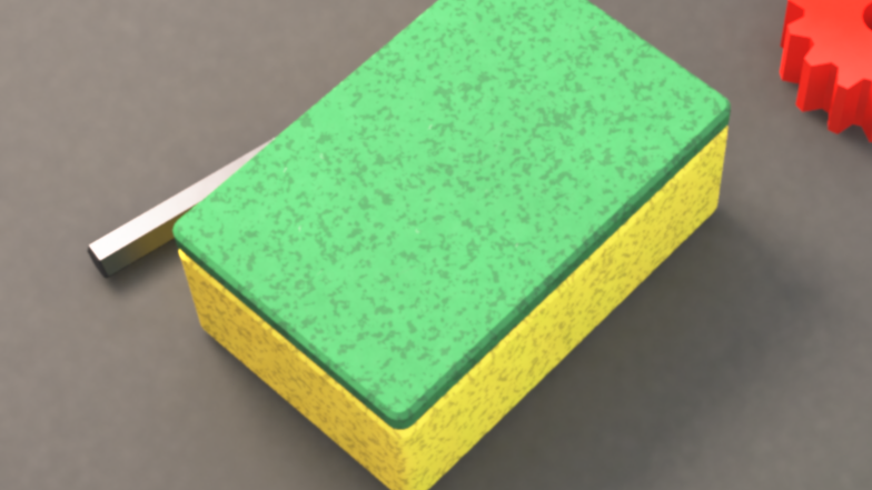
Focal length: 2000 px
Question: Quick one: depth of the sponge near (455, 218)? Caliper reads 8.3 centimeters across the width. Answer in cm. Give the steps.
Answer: Real size ≈ 8.3 cm (as stated)
Opposite edges: (338, 84), (584, 336)
Apparent size = √((584 − 338)² + (336 − 84)²) = 352 px
Depth = focal length × real size ÷ apparent size = 2000 × 8.3 ÷ 352 = 47.2 cm
